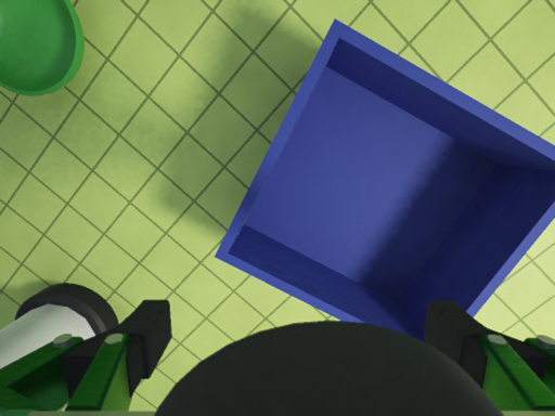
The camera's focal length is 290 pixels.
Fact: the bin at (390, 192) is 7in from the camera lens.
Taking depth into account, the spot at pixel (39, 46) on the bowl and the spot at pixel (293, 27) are 5.8in apart.
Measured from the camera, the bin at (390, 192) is 7in away.
